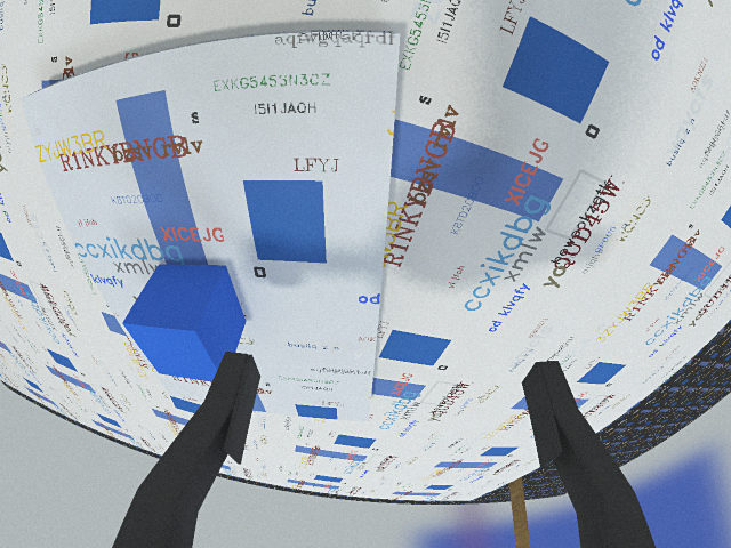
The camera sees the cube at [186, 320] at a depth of 11.4 centimetres.
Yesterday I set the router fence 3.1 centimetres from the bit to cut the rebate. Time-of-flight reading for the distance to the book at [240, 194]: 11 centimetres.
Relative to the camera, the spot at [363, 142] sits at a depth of 9.7 centimetres.
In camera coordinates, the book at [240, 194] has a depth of 11 centimetres.
